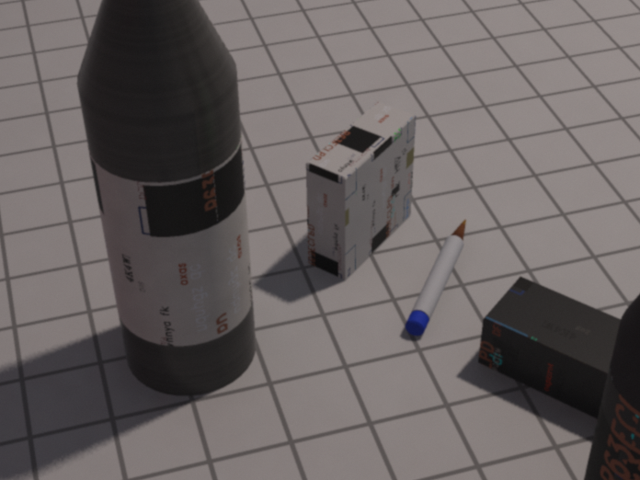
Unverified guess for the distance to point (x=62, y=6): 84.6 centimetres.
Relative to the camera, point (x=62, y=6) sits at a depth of 98.3 centimetres.
